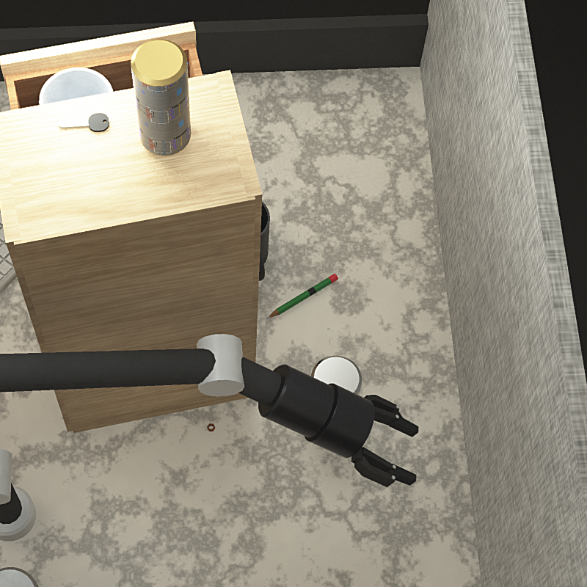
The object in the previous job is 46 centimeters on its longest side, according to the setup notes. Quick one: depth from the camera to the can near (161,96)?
129 centimeters
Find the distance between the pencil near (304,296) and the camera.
193 centimeters
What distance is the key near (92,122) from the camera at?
140 centimeters
